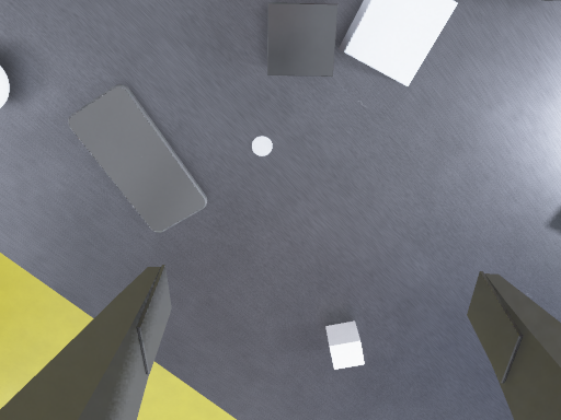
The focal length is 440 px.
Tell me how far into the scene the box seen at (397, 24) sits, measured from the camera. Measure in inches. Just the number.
14.7
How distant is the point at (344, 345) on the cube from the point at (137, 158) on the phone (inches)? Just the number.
12.1
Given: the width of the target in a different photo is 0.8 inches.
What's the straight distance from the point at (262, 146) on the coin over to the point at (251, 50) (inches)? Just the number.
3.6
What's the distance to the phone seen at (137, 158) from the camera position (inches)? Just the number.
17.4
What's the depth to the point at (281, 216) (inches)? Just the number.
18.9
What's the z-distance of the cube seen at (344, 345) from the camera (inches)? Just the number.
20.1
